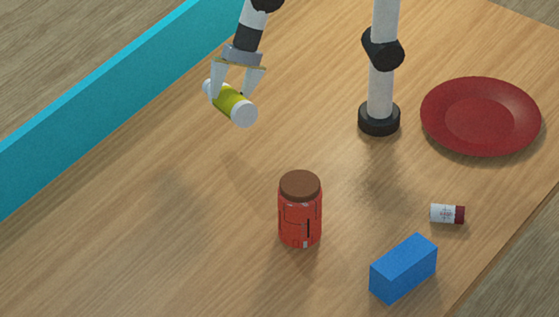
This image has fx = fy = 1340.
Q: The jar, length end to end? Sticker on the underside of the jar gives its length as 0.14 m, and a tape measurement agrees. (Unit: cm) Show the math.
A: Real span = 14.0 cm (as stated)
Answer: 14.0 cm
